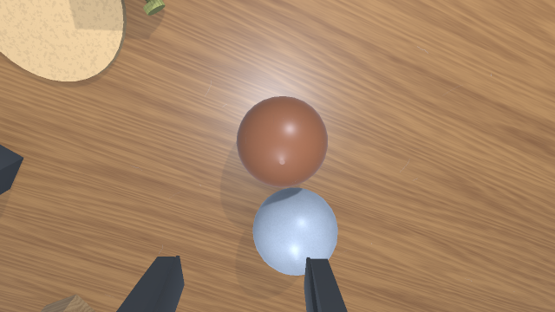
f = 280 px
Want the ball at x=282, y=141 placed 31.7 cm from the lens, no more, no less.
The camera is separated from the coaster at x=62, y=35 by 17.5 cm.
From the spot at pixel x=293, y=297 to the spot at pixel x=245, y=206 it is 11.6 cm.
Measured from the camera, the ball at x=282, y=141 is 14.9 cm away.
